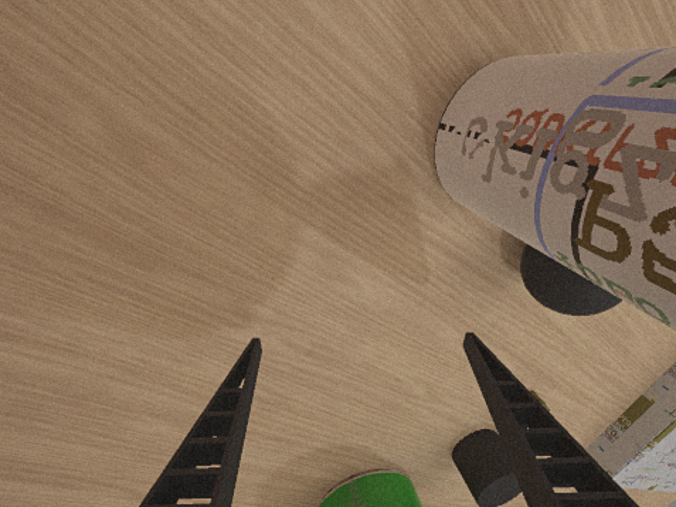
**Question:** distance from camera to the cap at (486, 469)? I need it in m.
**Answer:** 0.202

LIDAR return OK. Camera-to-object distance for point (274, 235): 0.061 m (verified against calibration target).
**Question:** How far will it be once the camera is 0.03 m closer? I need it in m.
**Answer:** 0.031

